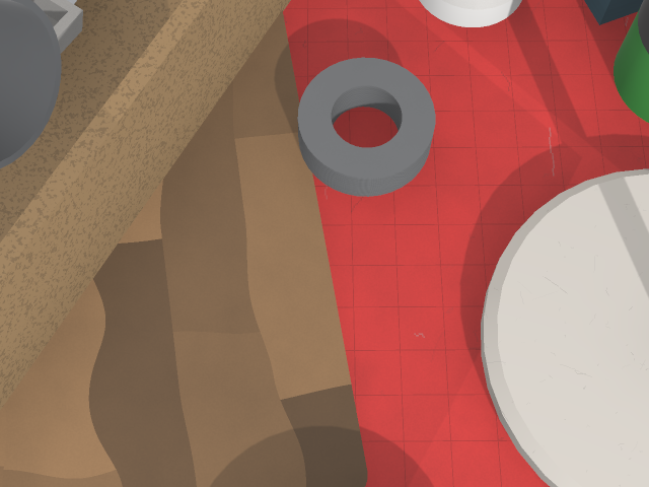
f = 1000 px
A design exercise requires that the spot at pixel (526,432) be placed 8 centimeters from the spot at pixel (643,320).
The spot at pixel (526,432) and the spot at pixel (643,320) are 7 centimeters apart.
